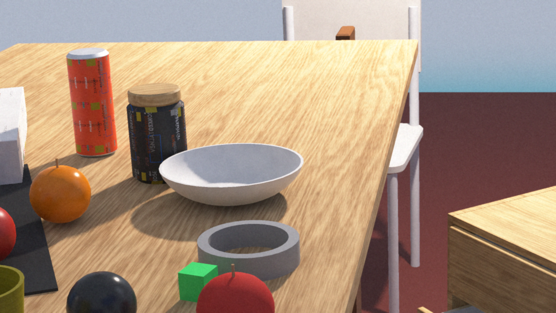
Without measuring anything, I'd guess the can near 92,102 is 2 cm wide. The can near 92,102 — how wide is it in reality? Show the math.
Distance ≈ 132.4 cm
Edges: (71, 105), (113, 100)
Size in the image = √((113 − 71)² + (105 − 100)²) = 42 px
Focal length ≈ 1050 px
Physical size = distance × size in the image / focal length = 132.4 × 42 / 1050 = 5.3 cm
